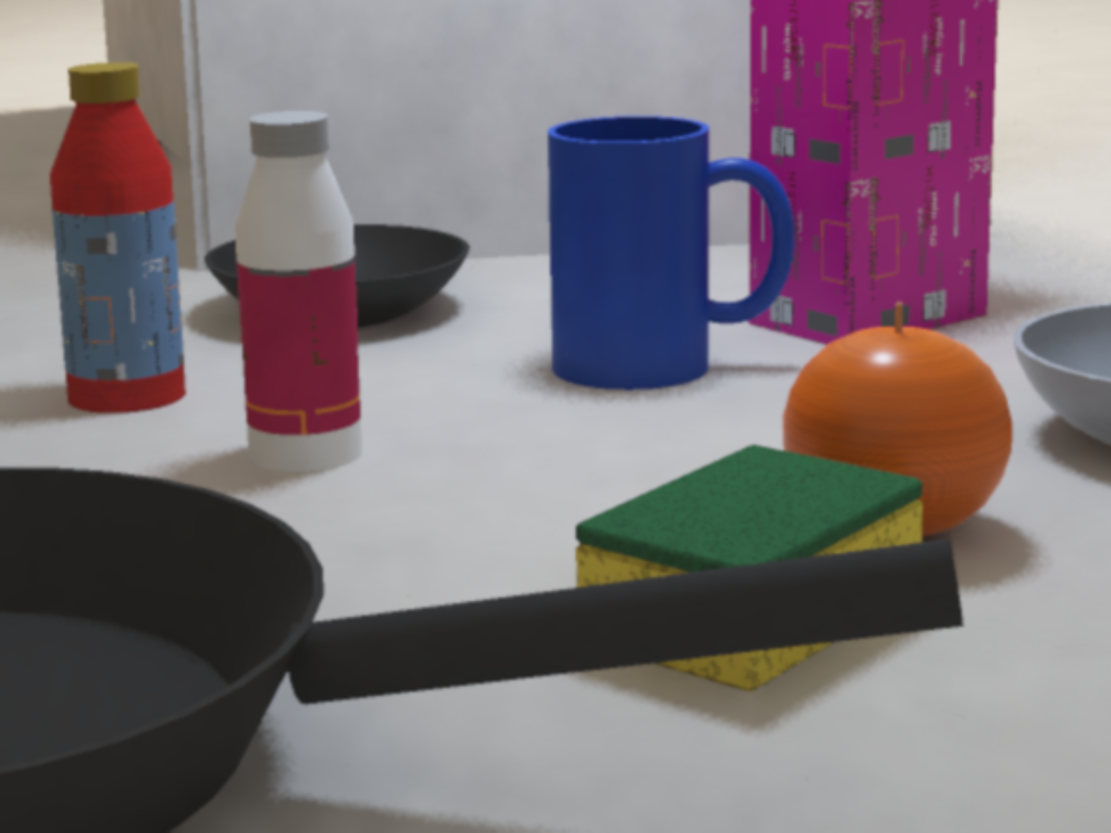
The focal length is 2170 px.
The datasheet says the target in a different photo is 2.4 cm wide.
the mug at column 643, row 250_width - 10.5 cm
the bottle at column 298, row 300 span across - 4.4 cm
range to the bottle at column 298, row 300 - 82.9 cm
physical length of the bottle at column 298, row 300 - 13.9 cm
